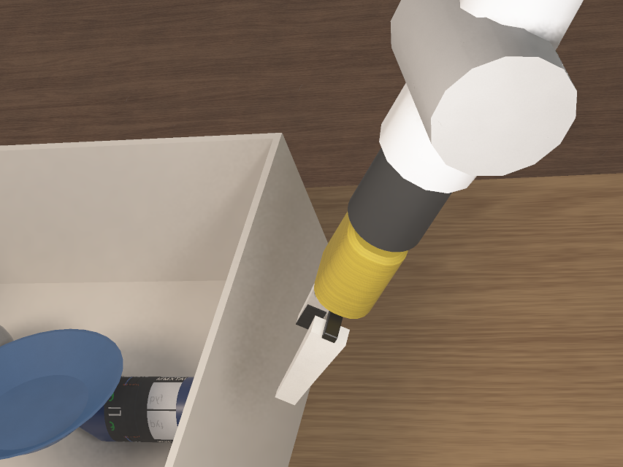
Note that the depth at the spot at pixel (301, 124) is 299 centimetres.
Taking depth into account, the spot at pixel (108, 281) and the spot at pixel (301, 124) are 141 centimetres apart.
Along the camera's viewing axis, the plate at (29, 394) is 147 centimetres out.
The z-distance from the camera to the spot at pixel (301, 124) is 299 centimetres.
